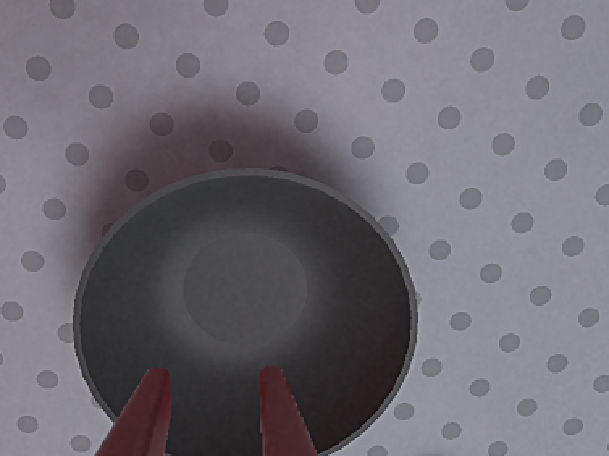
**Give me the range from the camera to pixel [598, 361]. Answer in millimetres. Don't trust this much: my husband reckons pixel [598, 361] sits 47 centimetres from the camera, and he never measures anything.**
373 mm

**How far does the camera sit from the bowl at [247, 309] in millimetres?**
338 mm

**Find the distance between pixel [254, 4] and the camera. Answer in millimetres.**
289 mm

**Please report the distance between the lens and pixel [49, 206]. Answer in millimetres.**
313 mm

